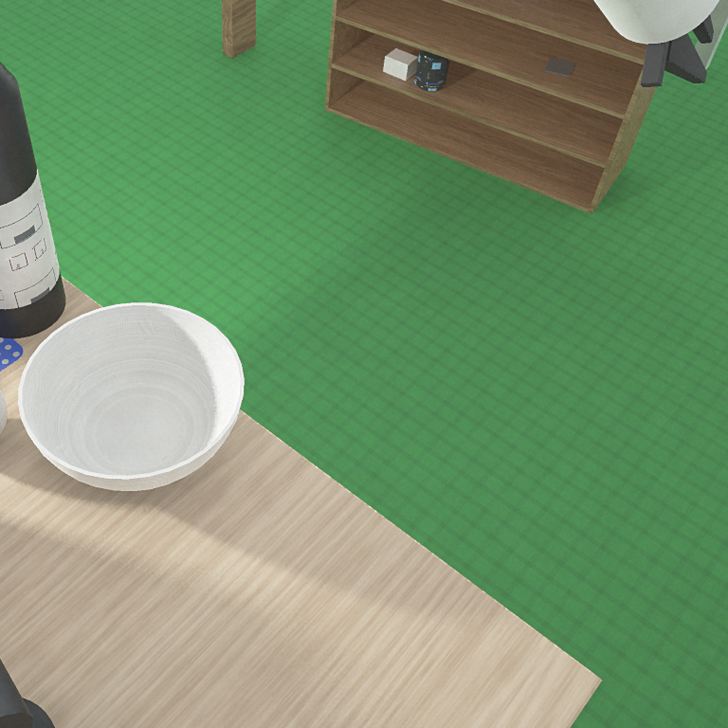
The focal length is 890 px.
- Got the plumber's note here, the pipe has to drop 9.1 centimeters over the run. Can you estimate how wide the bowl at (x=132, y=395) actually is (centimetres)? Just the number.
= 17.8
